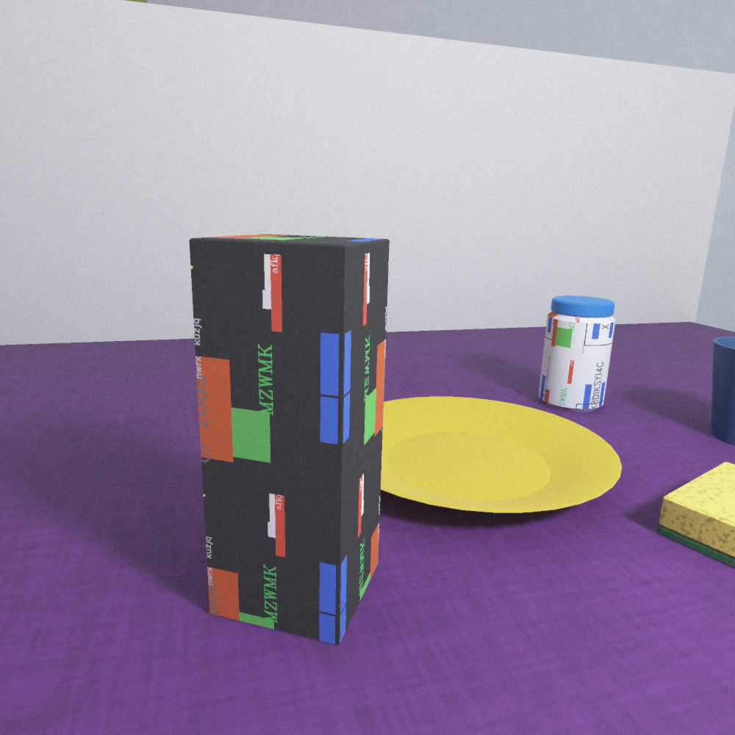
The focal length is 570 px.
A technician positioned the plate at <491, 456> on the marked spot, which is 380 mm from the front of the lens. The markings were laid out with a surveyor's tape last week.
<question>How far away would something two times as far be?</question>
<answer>Going by the figure you gave, it's 760 mm.</answer>
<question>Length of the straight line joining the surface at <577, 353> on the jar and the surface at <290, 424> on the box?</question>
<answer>I get 335 mm.</answer>
